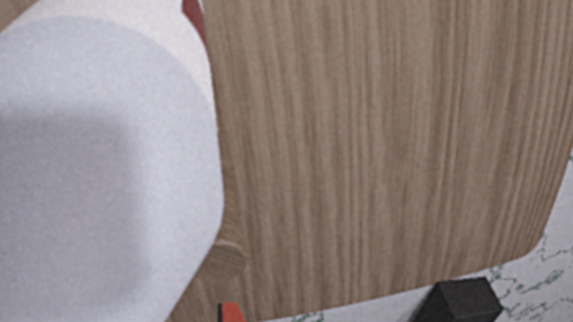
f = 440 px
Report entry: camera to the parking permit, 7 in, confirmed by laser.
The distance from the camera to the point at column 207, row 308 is 11 in.
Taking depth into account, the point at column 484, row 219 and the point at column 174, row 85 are 11 in apart.
